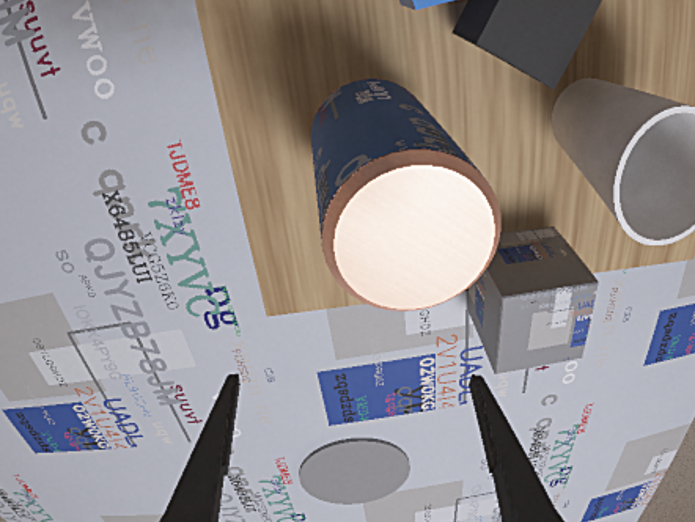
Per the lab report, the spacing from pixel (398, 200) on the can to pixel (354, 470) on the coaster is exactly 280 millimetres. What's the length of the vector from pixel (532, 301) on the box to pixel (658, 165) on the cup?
89 millimetres
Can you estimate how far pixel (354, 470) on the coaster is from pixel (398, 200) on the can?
280 millimetres
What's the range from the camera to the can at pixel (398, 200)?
142 millimetres
